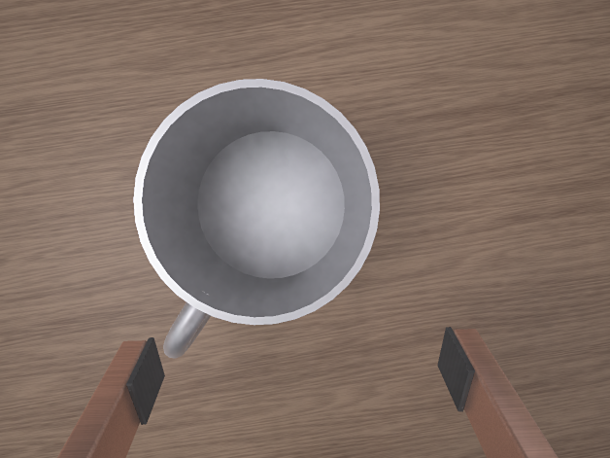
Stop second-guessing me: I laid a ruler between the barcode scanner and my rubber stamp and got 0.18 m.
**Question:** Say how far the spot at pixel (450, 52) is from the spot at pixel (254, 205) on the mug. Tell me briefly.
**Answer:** 0.145 m or so.

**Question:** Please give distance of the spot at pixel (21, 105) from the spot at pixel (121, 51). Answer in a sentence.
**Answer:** I'd say 0.065 m.

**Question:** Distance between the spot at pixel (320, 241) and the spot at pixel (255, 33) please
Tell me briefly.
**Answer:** Just about 0.126 m.

